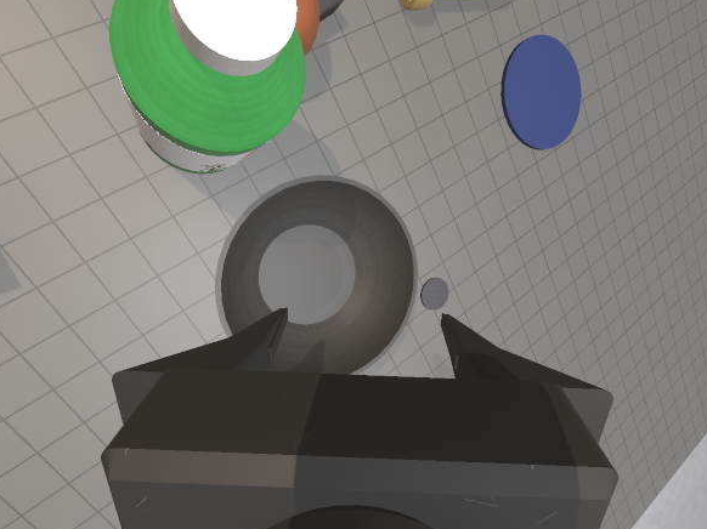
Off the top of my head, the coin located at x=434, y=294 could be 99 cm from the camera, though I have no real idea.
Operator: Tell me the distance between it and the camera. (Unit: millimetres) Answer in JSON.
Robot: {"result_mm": 312}
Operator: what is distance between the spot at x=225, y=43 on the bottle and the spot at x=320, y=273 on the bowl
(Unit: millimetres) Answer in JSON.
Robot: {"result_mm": 180}
